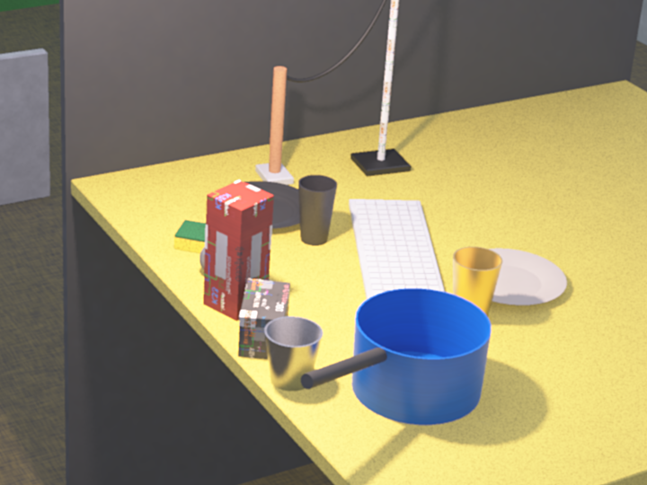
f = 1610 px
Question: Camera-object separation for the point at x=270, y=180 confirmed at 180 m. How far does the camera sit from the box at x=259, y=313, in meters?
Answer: about 2.43 m

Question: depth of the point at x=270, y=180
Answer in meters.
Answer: 180 m can't be right. It looks like about 2.96 m.

